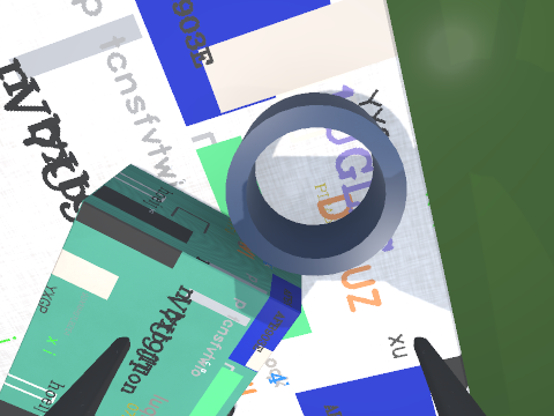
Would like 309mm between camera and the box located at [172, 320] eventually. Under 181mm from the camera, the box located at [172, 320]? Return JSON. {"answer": false}
